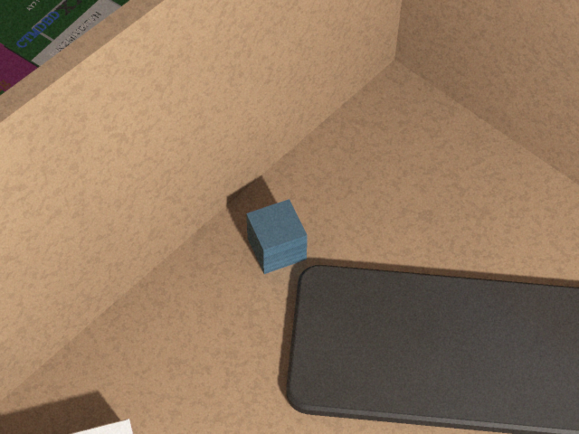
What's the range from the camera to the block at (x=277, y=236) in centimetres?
Estimated at 56.9 cm.
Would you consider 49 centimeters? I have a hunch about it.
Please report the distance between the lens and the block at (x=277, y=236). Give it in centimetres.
Around 56.9 cm.
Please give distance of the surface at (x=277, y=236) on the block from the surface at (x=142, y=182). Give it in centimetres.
It comes to 7.7 cm.
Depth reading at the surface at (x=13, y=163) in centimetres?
44.4 cm.
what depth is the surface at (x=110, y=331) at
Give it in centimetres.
56.6 cm or so.
